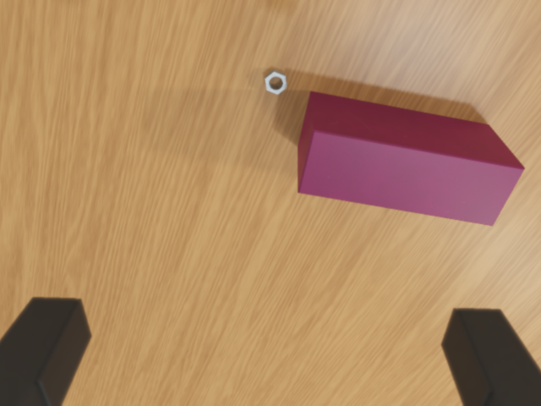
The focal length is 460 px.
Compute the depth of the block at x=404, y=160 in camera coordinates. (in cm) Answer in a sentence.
The depth of the block at x=404, y=160 is 19.2 centimetres.
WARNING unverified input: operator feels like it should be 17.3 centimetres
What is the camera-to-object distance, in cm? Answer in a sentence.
The block at x=404, y=160 has a depth from the camera of 19.2 centimetres.
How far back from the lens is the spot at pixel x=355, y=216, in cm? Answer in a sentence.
The scene depth at the spot at pixel x=355, y=216 is 26.5 centimetres.
